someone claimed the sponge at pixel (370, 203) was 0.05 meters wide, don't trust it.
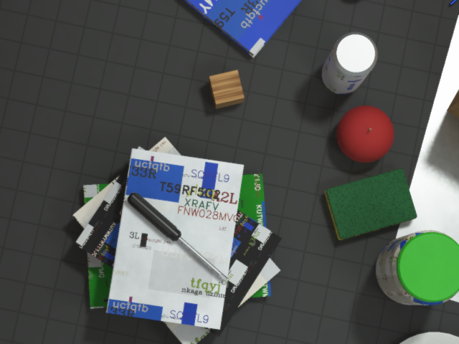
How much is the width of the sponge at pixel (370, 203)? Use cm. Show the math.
Depth ≈ 151.3 cm
Opposite edges: (363, 178), (377, 228)
Size in the image = √((377 − 363)² + (228 − 178)²) = 52 px
Focal length ≈ 1210 px
Real size = depth × size in the image / focal length = 151.3 × 52 / 1210 = 6.5 cm
